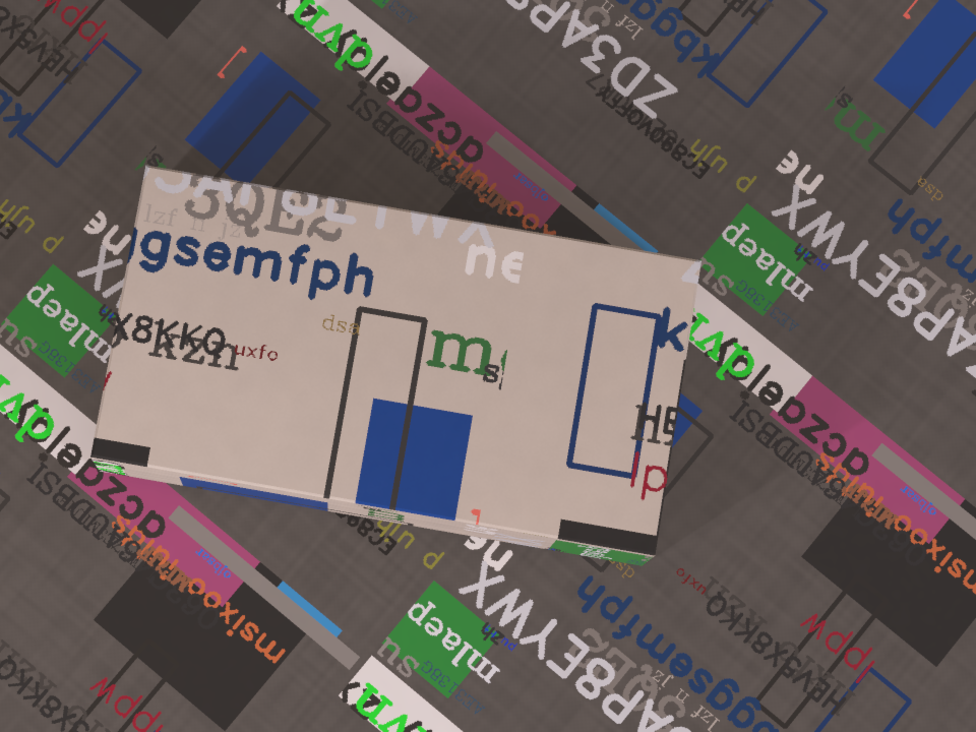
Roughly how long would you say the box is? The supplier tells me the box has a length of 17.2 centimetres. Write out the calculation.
Physical size ≈ 17.2 cm, as given
There's nothing to calculate: the length is 17.2 cm.
